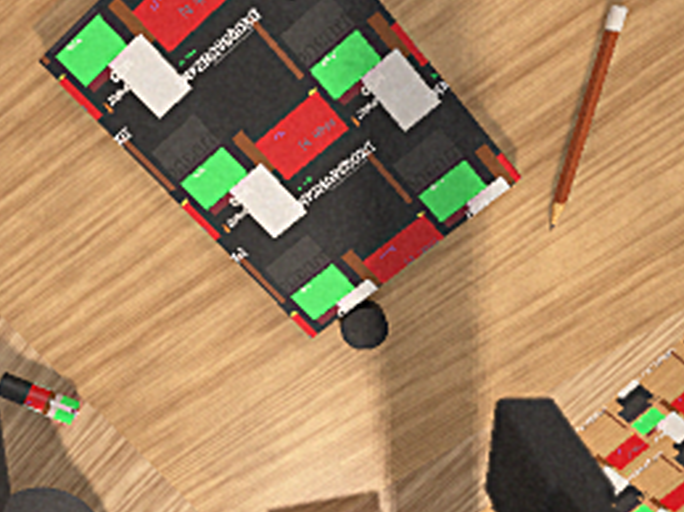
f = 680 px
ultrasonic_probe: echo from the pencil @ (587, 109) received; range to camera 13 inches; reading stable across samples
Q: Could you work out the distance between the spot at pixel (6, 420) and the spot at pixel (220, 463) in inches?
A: 4.8
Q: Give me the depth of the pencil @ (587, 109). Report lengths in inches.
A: 13
